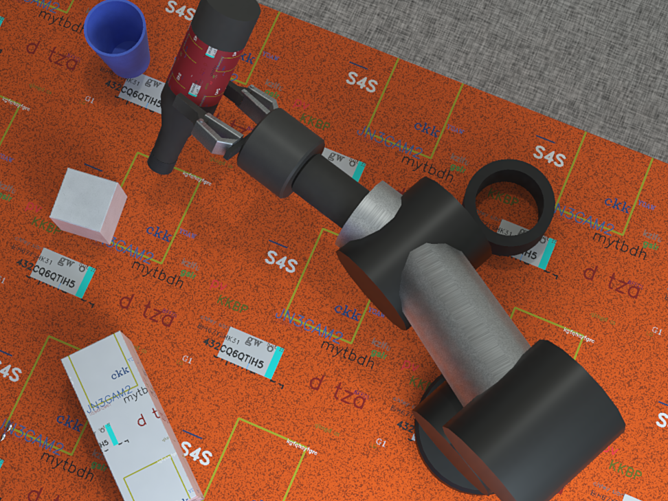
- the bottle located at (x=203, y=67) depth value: 1298 millimetres
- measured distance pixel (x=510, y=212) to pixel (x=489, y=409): 418 millimetres
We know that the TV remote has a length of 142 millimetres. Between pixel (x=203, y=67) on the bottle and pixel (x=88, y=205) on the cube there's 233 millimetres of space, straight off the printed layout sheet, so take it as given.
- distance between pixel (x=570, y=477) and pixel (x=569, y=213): 448 millimetres
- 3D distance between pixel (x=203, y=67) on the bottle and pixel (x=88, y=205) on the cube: 233 millimetres
